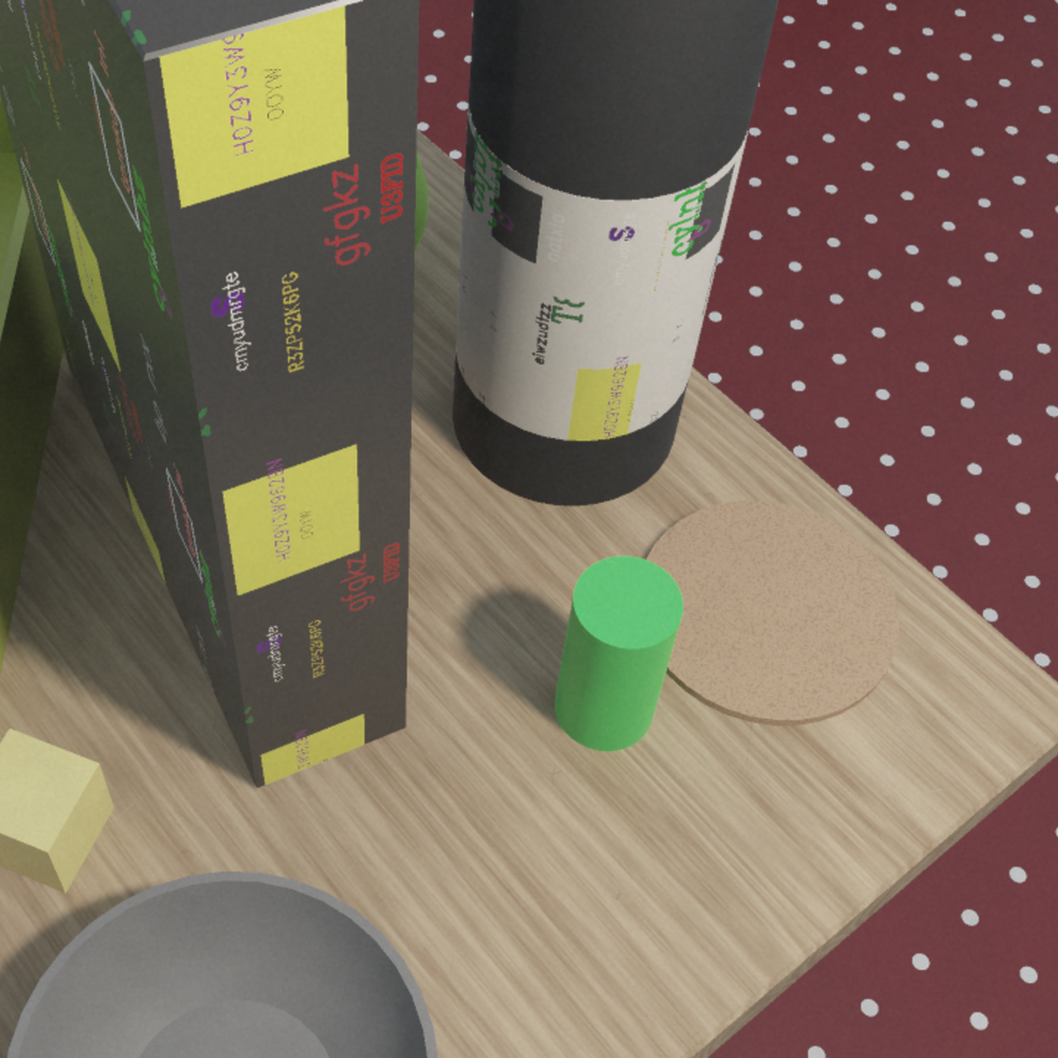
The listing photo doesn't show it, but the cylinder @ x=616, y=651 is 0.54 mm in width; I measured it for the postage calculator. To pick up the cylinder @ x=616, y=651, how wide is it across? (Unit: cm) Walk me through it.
0.54 mm can't be right, so I'll go by the picture.
Distance from the camera ≈ 49.7 cm
Edge pixels: (566, 639), (666, 668)
Apparent size = √((666 − 566)² + (668 − 639)²) = 104 px
Focal length ≈ 1580 px
True size = distance from the camera × apparent size ÷ focal length = 49.7 × 104 ÷ 1580 = 3.3 cm
